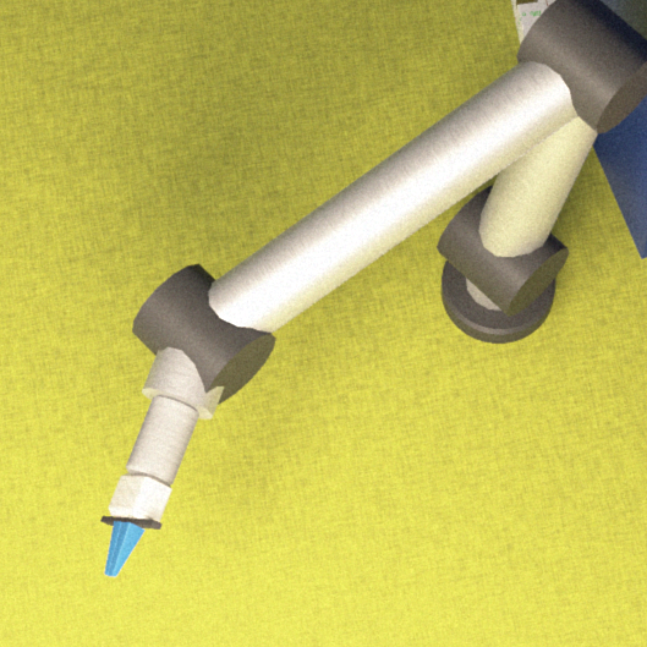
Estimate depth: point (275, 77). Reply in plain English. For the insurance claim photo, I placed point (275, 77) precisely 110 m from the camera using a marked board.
110 m can't be right. It looks like about 2.34 m.
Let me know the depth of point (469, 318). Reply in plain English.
That's 2.2 m.
